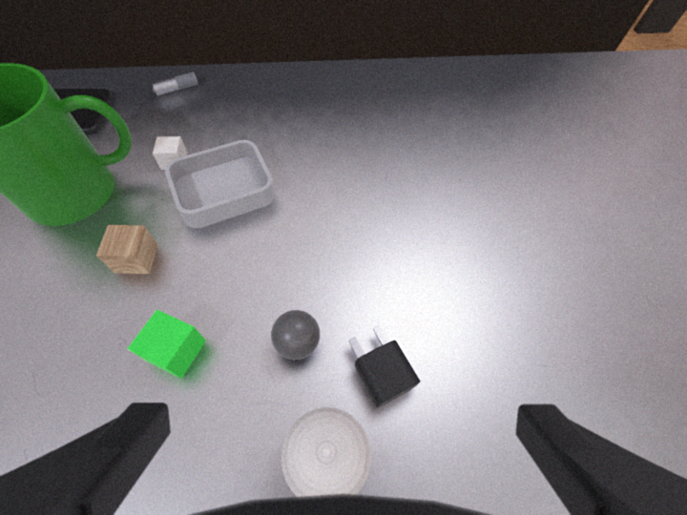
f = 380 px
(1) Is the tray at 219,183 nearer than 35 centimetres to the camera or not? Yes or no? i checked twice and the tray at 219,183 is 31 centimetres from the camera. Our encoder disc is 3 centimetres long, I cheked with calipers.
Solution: Yes.
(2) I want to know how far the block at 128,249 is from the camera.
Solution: Roughly 25 centimetres.
